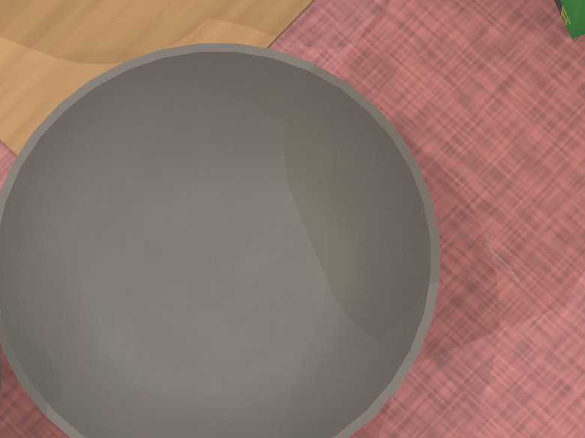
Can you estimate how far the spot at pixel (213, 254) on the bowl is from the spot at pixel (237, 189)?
24 mm
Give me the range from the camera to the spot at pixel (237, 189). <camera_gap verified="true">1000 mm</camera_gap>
1000 mm
